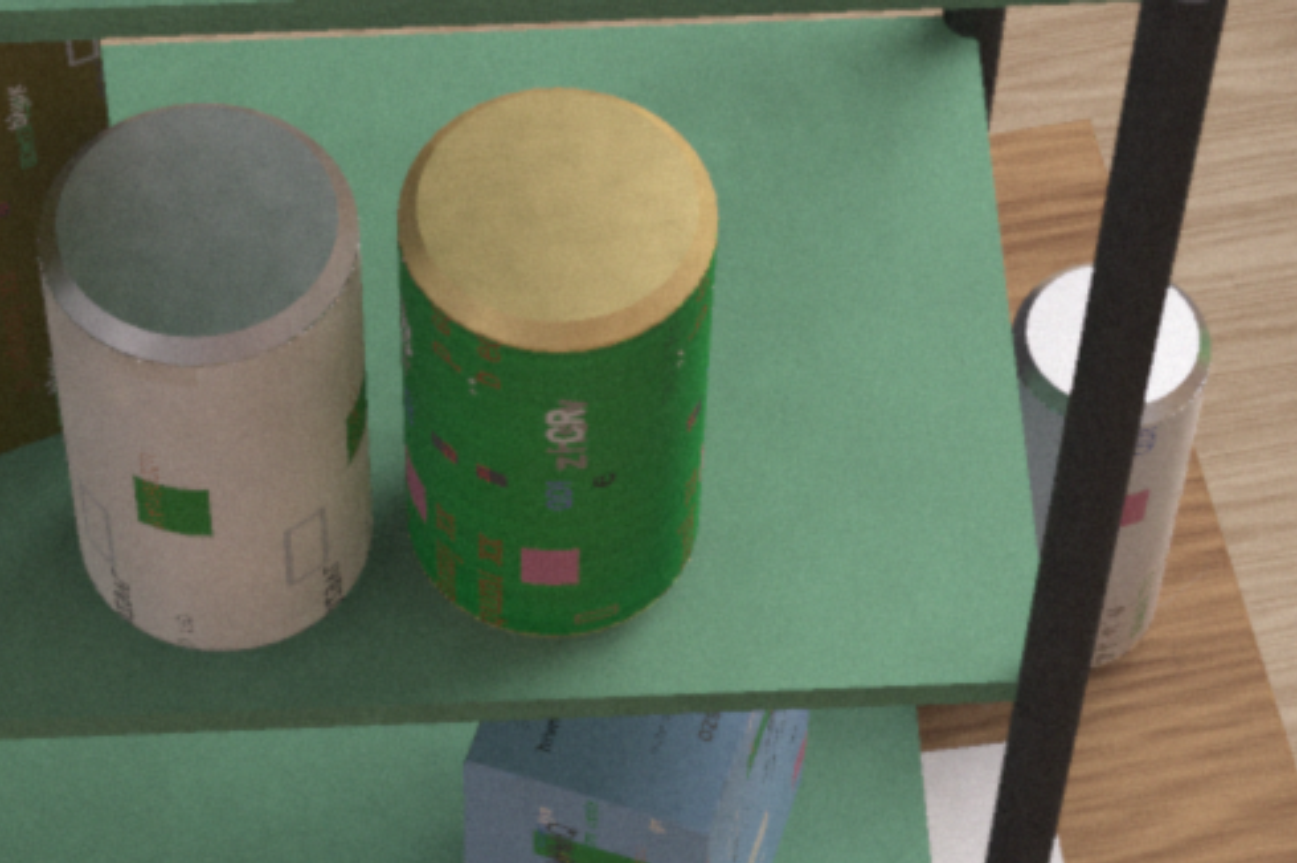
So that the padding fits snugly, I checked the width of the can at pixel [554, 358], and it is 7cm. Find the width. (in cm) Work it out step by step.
Physical size = 7.0 cm, as given
So the width is 7.0 cm.
